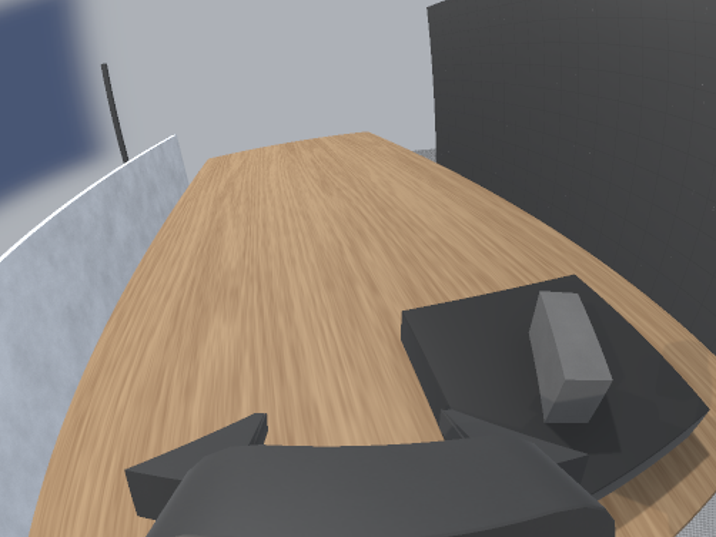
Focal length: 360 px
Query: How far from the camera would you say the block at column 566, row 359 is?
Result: 171 mm
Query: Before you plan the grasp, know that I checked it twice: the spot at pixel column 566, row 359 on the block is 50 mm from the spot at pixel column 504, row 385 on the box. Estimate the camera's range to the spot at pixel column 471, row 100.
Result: 1079 mm
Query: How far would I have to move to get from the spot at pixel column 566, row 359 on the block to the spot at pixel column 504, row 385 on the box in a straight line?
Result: 50 mm
